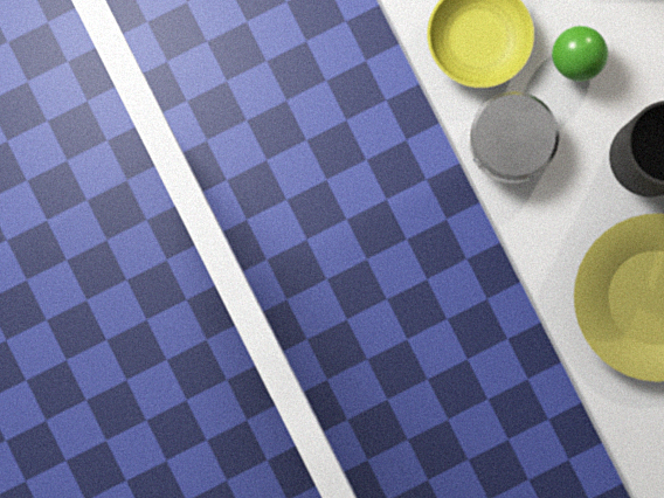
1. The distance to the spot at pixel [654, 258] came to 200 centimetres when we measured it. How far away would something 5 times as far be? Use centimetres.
It works out to 1000 cm.
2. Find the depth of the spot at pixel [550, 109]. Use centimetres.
198 cm.
